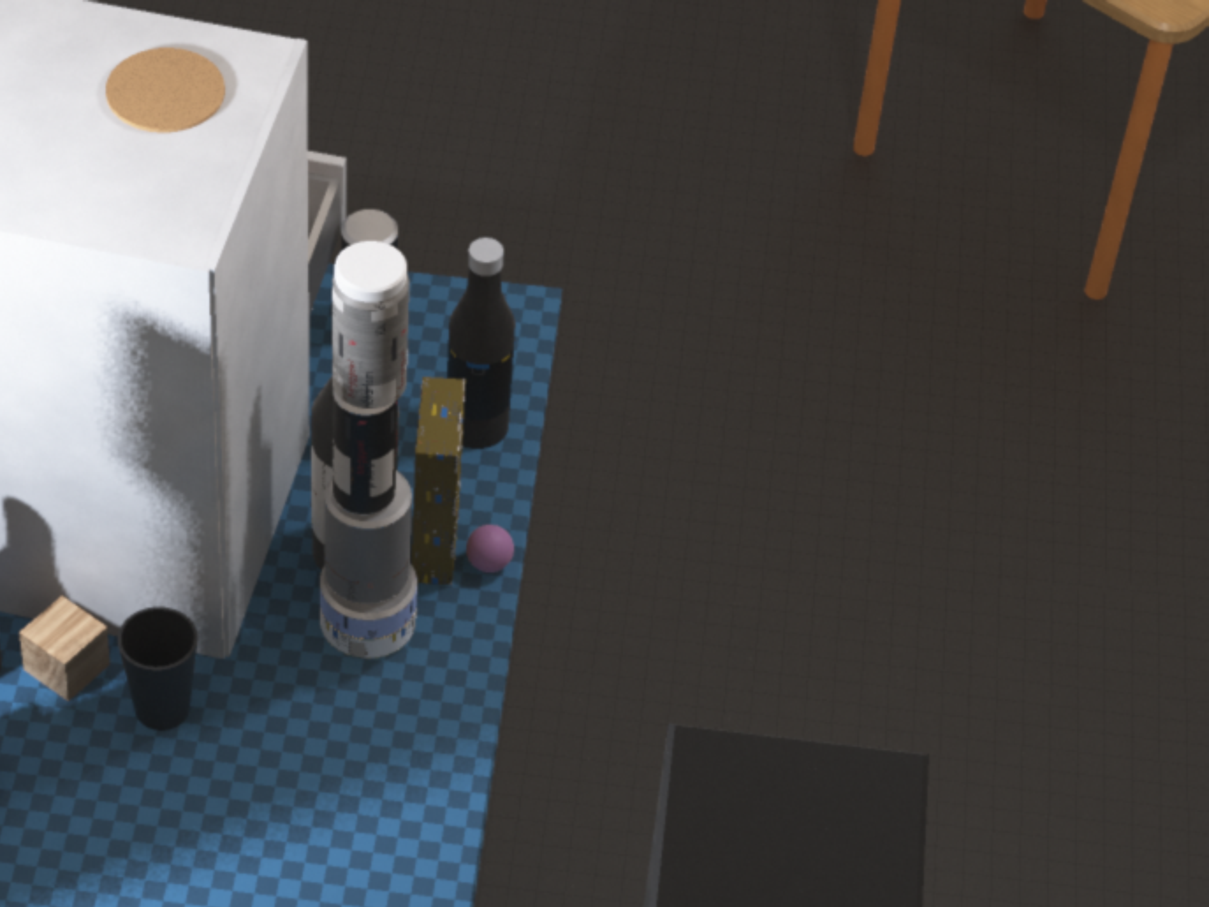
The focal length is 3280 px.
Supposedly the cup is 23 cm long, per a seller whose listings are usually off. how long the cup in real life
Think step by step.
Distance from the camera ≈ 282.7 cm
Opposite edges: (157, 608), (157, 730)
Size in pixels = 730 − 608 = 122 px
Real size = distance from the camera × size in pixels ÷ focal length = 282.7 × 122 ÷ 3280 = 10.5 cm
